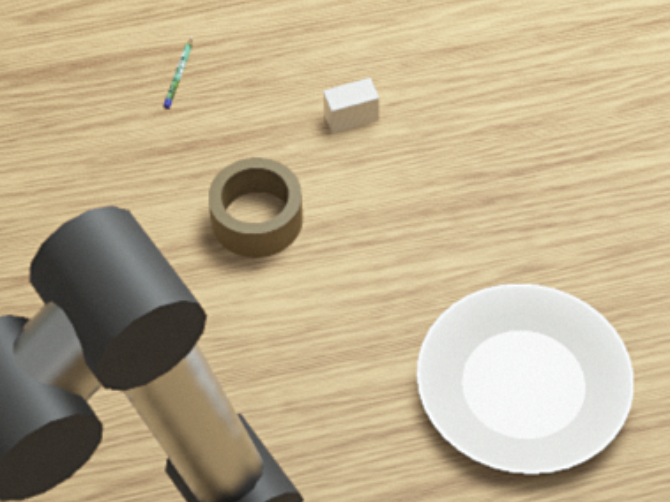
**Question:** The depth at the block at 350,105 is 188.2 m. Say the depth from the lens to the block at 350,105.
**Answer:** About 188.2 centimetres, going by the photo. Is 188.2 m a typo?

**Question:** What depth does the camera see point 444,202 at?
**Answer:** 185.8 centimetres

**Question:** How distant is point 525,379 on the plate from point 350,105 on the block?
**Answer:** 38.9 centimetres

